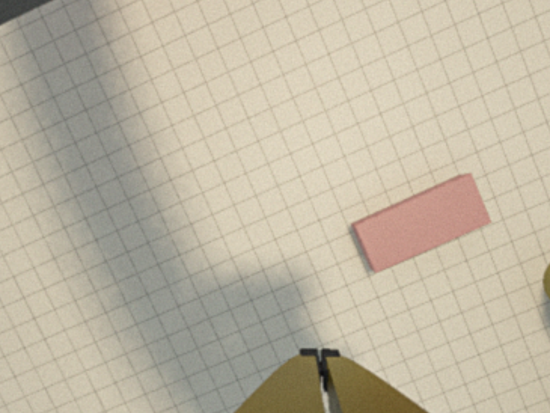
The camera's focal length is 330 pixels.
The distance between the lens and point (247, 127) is 259 millimeters.
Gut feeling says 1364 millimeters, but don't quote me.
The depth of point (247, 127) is 259 millimeters.
